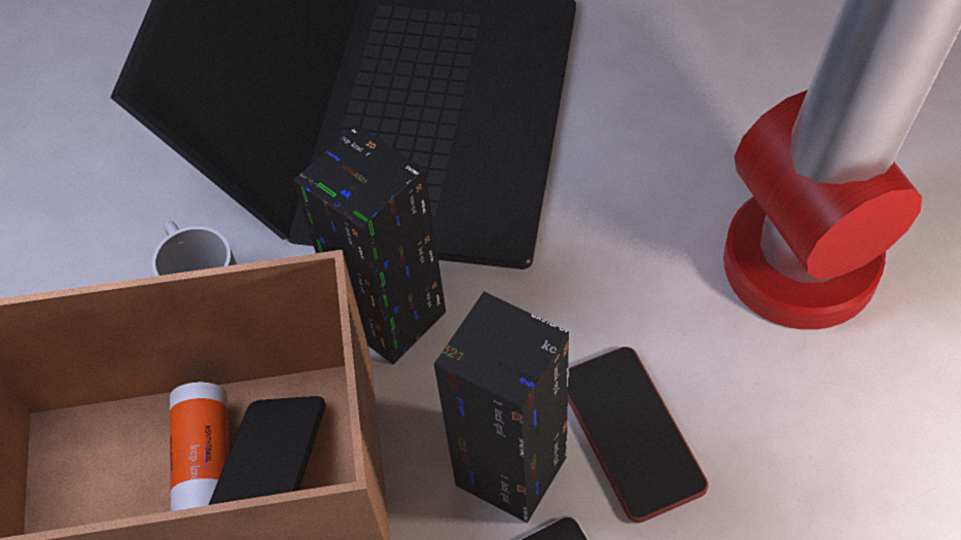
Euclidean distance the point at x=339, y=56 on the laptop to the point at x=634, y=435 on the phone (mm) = 513
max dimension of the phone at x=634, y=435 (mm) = 151
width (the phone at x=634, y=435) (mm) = 73
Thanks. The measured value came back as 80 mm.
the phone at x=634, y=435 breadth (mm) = 80
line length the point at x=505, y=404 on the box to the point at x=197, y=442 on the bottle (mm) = 330
